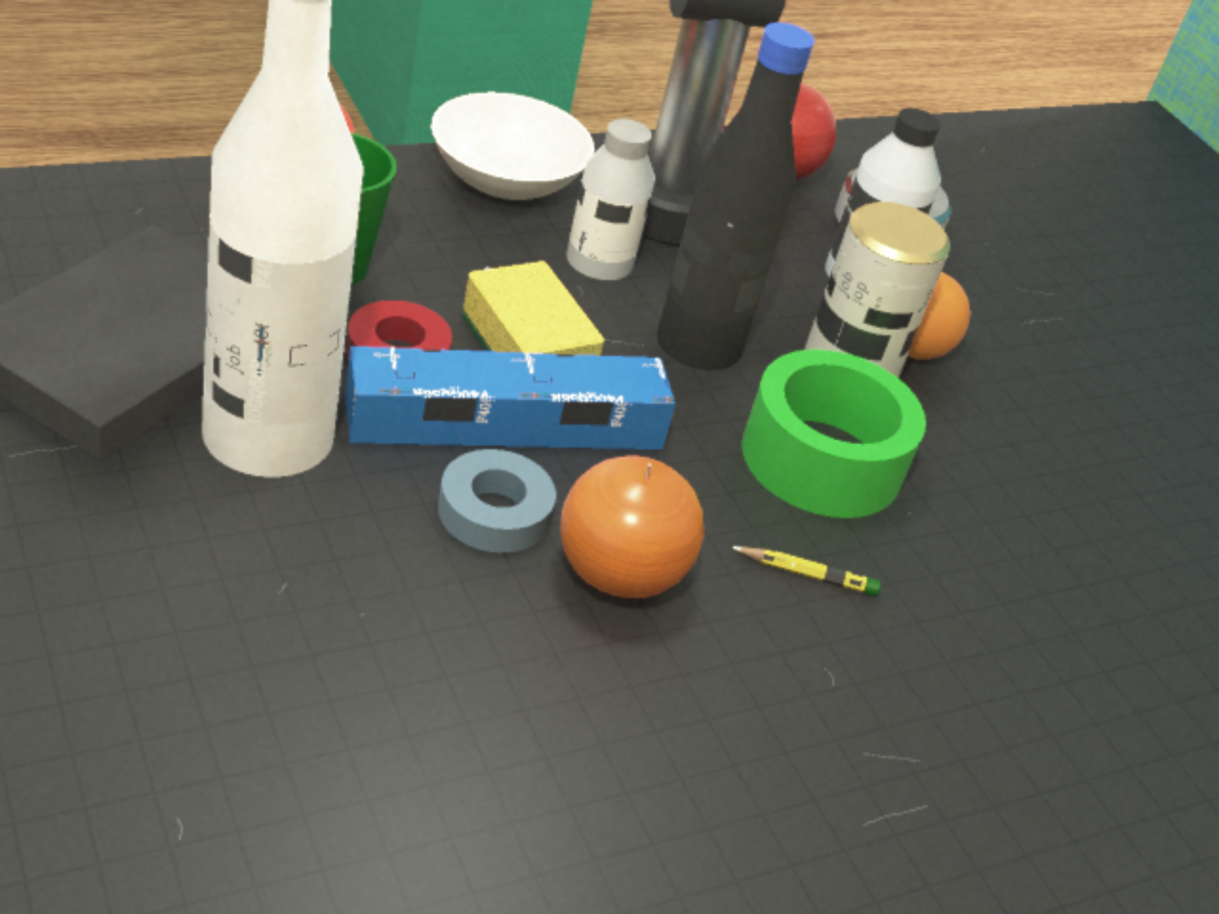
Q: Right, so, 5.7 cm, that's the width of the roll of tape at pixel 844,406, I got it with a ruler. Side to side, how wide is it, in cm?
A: 5.7 cm.
